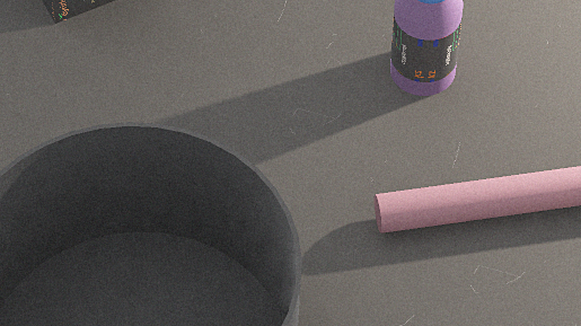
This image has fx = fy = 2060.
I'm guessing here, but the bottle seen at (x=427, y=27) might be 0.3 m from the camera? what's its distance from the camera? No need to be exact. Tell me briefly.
1.3 m, roughly.
